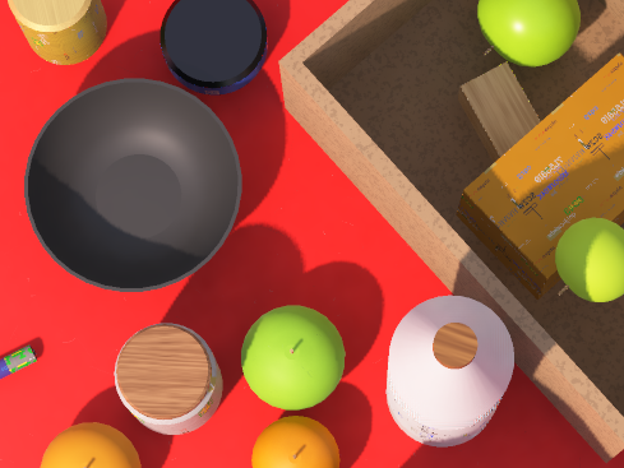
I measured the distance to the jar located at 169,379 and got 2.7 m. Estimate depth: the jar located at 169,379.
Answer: 2.7 m
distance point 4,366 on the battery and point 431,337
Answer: about 0.58 m
